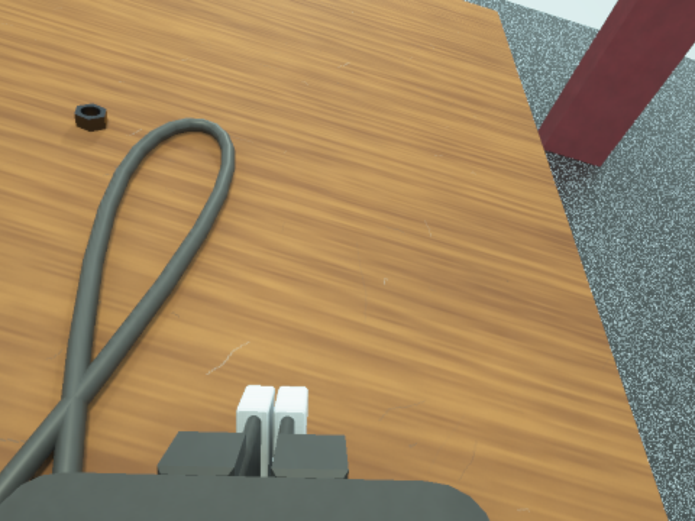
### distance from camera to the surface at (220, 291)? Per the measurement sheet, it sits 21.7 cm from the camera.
21.7 cm.

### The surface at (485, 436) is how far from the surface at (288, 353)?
9.1 cm.

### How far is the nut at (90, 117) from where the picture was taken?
27 cm.

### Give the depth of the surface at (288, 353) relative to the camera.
20.3 cm.

